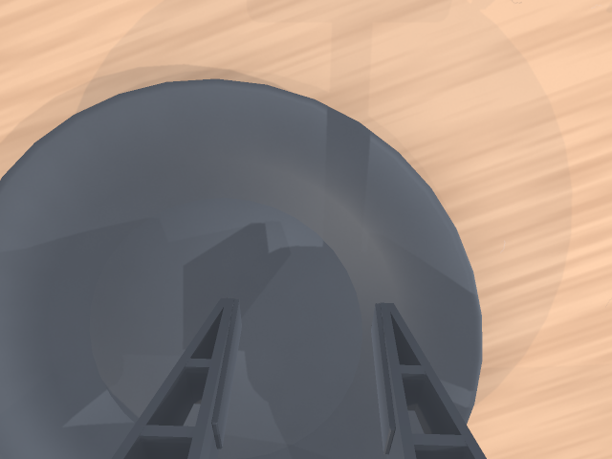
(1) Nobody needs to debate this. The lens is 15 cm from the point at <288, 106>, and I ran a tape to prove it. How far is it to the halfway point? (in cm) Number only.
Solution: 7.5
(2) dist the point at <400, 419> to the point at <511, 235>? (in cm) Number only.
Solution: 10.3
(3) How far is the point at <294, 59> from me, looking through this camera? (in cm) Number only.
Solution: 16.7
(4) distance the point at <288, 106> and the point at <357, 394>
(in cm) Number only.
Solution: 10.8
